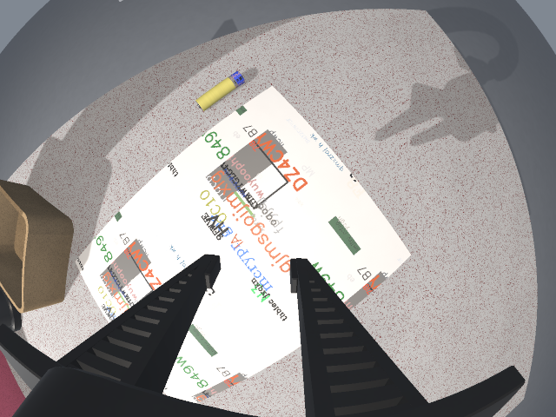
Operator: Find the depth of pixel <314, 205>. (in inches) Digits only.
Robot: 7.9
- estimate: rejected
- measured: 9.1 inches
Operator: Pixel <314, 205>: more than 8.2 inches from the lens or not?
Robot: Yes
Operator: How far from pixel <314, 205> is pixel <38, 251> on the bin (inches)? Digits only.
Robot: 13.1
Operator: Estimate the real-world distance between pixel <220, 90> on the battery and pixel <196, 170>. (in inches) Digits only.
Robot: 3.6
